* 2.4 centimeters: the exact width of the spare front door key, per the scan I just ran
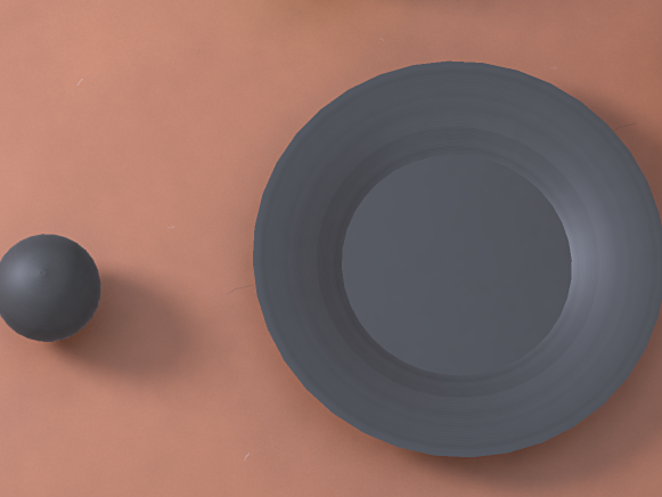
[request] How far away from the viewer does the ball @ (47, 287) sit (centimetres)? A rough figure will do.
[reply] Maybe 99 centimeters.
